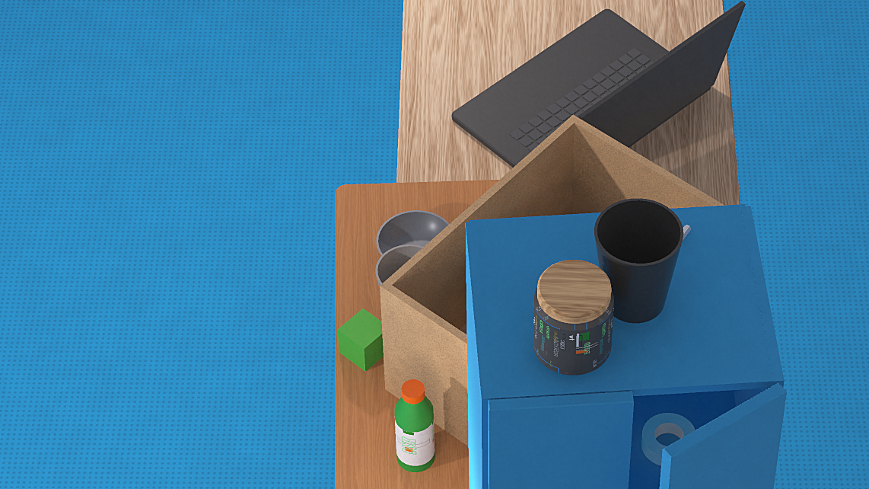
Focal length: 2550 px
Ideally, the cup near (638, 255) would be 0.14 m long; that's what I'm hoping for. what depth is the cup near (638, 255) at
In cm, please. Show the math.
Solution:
Real span ≈ 12.6 cm
Opposite edges: (615, 317), (647, 200)
Span in pixels = √((647 - 615)² + (317 - 200)²) = 121 px
Distance from the camera = focal length × real span / span in pixels = 2550 × 12.6 / 121 = 265.5 cm
